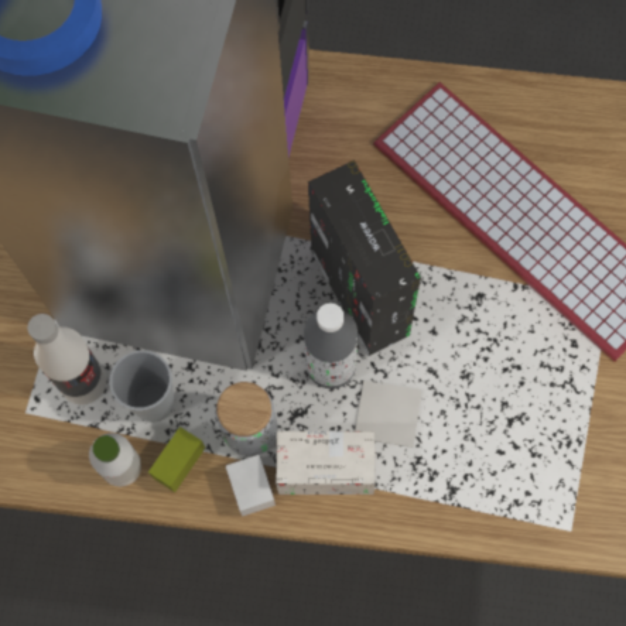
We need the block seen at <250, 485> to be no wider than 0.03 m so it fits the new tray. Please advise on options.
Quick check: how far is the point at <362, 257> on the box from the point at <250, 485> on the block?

approximately 0.32 m

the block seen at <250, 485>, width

approximately 0.04 m

